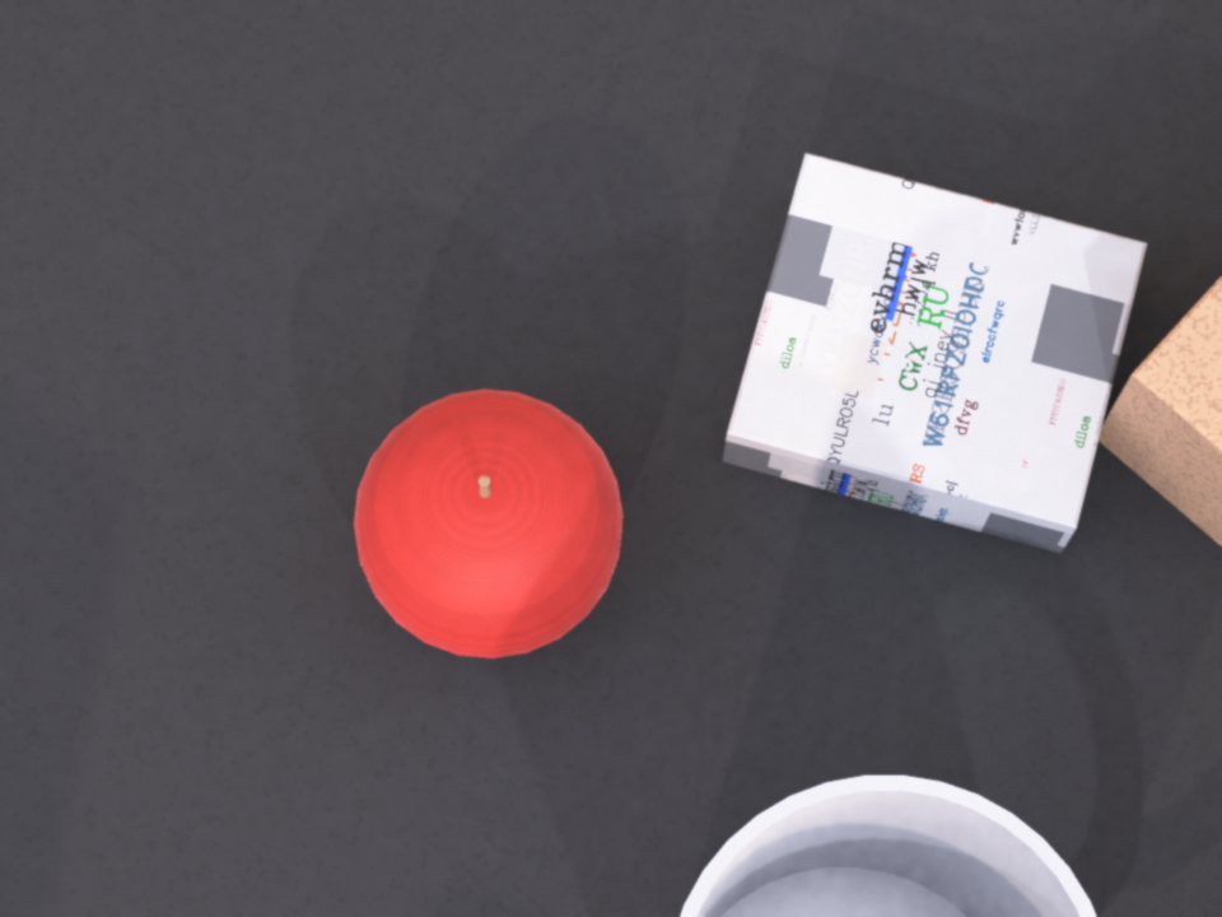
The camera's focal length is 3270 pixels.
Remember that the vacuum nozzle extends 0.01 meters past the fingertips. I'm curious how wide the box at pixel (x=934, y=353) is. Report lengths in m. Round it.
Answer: approximately 0.08 meters
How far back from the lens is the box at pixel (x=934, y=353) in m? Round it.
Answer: approximately 0.76 meters
